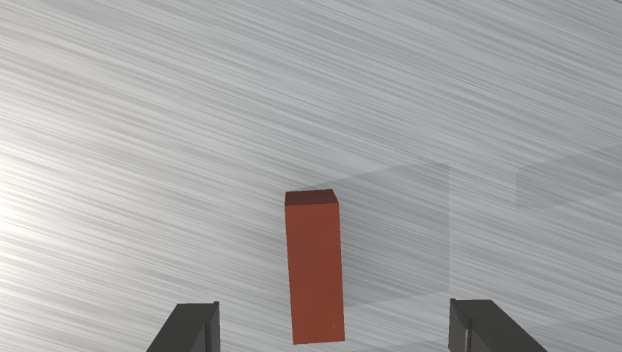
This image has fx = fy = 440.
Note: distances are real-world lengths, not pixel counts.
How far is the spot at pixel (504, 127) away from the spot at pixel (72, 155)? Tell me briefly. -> I get 22.1 cm.
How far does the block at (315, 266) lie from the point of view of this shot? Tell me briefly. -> Maybe 20.1 cm.
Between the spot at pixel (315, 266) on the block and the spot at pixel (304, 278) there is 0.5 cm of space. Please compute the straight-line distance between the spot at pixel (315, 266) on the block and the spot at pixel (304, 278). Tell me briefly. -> The answer is 0.5 cm.
